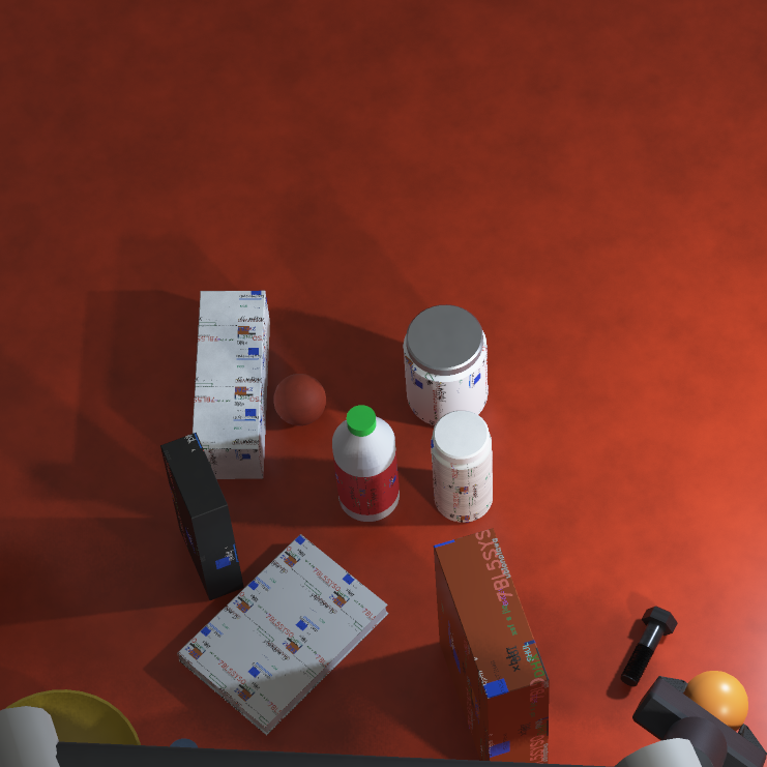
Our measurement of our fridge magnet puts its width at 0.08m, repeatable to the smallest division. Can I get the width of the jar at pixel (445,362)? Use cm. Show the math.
Depth ≈ 297.8 cm
Endpoints: (404, 367), (487, 361)
Size in pixels = √((487 - 404)² + (367 - 361)²) = 83 px
Focal length ≈ 2810 px
True size = depth · size in pixels / focal length = 297.8 · 83 / 2810 = 8.8 cm
